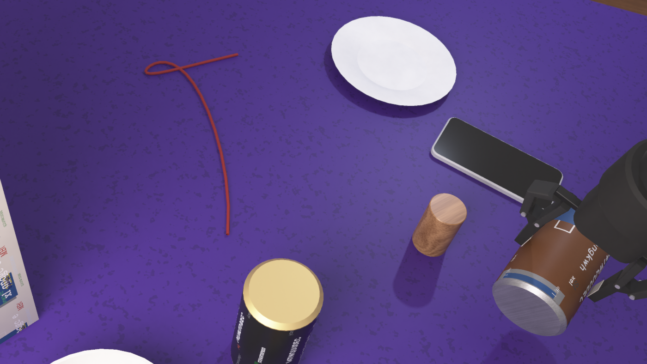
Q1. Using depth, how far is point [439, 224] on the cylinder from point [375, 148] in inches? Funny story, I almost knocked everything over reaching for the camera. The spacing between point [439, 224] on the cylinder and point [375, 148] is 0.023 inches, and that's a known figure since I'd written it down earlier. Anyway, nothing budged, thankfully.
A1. Roughly 6.4 inches. The 0.023 inches figure must have the wrong number or unit.

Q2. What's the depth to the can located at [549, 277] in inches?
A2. 24.3 inches

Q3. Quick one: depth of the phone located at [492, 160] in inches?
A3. 33.8 inches

